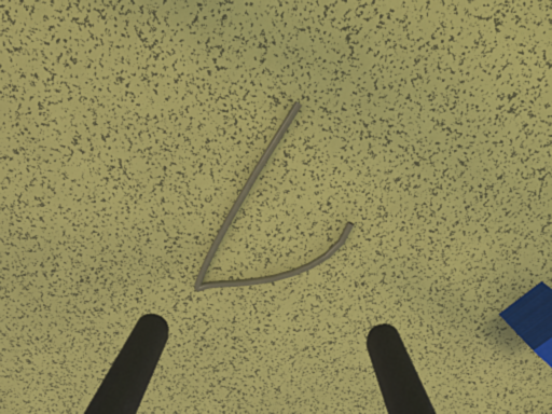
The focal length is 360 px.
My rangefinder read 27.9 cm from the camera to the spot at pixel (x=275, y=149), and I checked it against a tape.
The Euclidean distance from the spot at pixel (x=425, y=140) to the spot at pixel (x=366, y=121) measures 4.9 cm.
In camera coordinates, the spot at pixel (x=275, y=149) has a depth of 27.9 cm.
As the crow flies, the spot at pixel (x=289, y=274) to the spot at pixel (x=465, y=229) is 15.3 cm.
